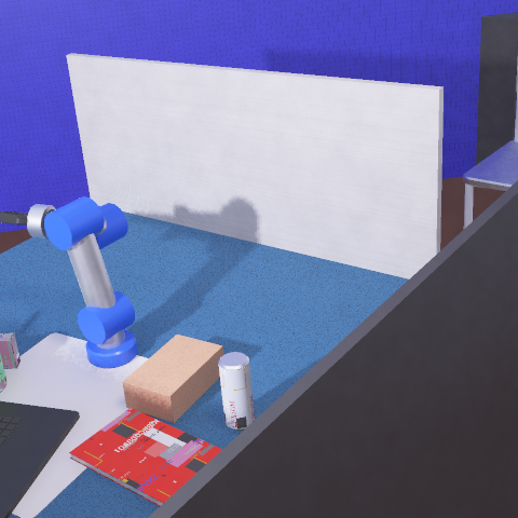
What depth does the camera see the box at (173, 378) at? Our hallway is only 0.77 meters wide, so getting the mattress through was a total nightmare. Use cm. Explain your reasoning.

Real span ≈ 19.1 cm
Edges: (139, 411), (208, 342)
Apparent span = √((208 − 139)² + (411 − 342)²) = 98 px
Focal length ≈ 880 px
Depth = focal length × real span / apparent span = 880 × 19.1 / 98 = 171.5 cm
